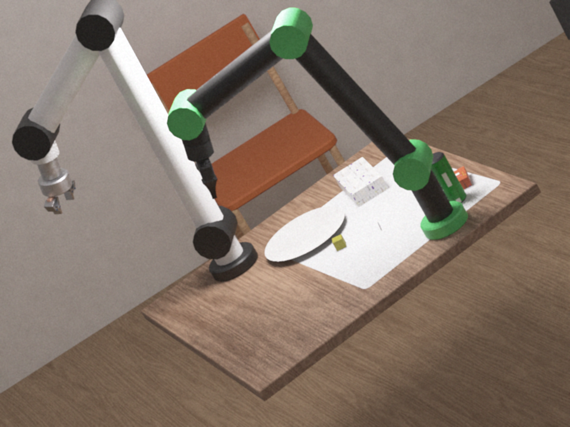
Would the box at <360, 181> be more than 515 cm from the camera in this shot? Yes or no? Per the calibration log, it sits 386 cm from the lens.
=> no
